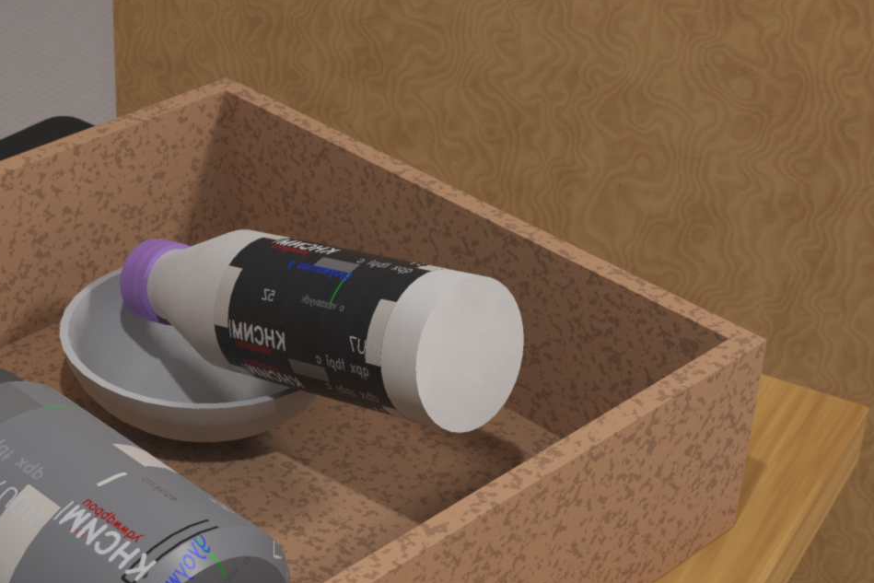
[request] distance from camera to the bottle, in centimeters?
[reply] approx. 62 cm
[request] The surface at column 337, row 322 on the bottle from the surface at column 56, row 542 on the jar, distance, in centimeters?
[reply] approx. 13 cm
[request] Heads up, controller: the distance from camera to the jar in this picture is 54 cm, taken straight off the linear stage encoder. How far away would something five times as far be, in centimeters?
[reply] 270 cm
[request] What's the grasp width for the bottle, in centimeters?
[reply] approx. 5 cm
